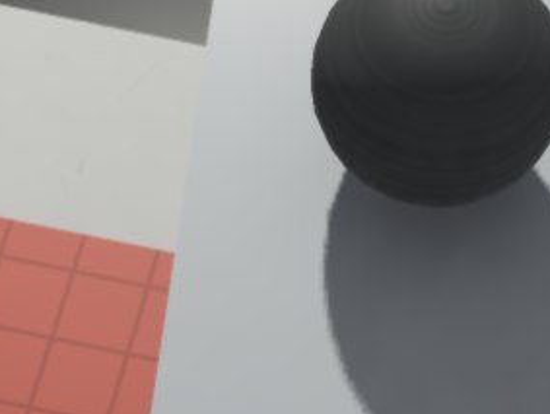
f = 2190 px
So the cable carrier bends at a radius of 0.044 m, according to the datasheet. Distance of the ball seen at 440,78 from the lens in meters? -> approximately 0.534 m
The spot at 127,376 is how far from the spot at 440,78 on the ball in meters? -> approximately 0.376 m
